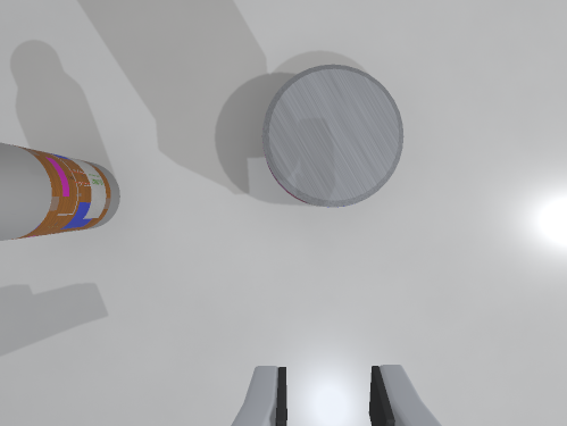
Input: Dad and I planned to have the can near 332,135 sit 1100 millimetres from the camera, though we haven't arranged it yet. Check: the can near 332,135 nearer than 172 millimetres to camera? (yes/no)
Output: no
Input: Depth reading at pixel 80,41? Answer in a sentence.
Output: The distance between the lens and pixel 80,41 is 266 millimetres.
